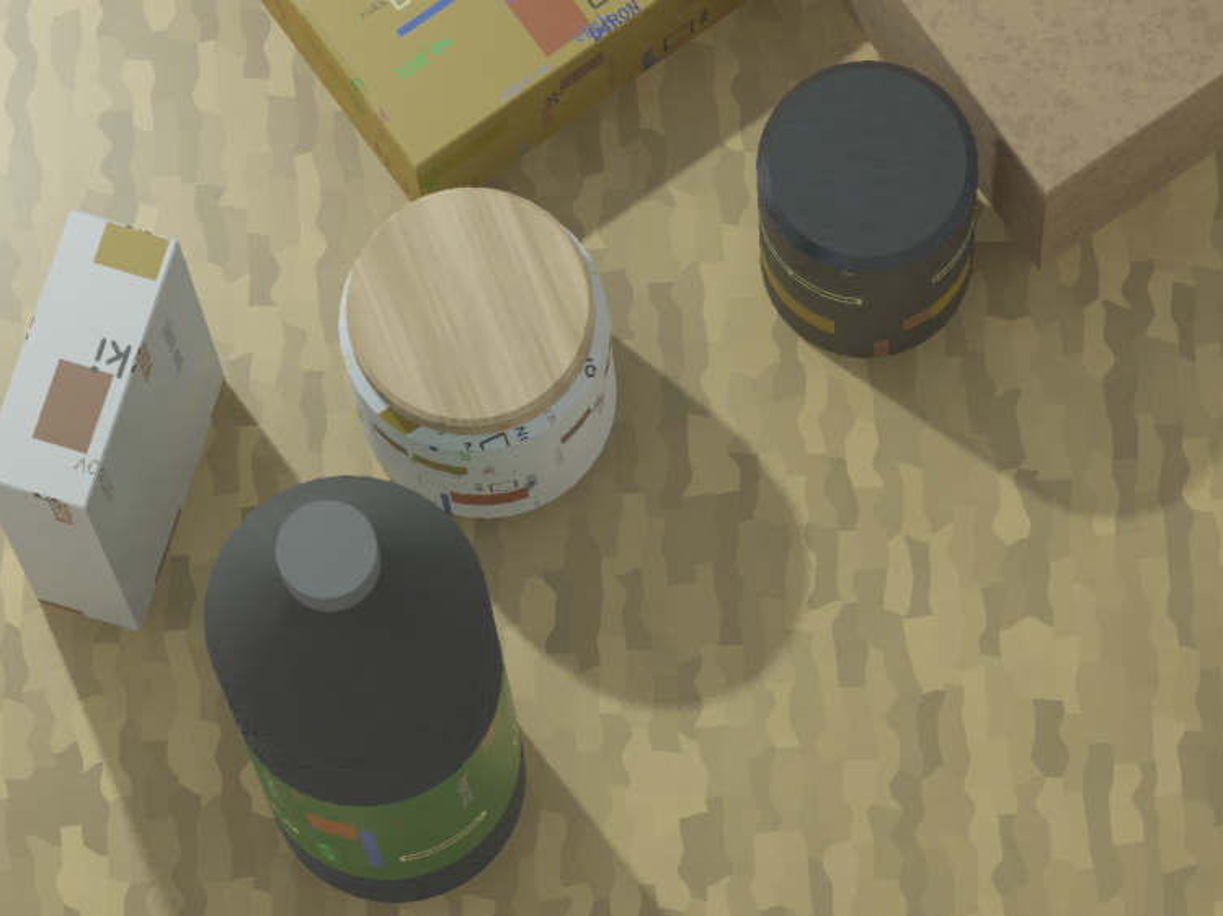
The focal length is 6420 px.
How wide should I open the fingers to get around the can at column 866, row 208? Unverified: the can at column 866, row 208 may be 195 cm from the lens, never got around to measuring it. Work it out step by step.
Depth ≈ 213.3 cm
Opposite edges: (758, 208), (975, 208)
Apparent span = 975 − 758 = 217 px
Physical span = depth × apparent span ÷ focal length = 213.3 × 217 ÷ 6420 = 7.2 cm
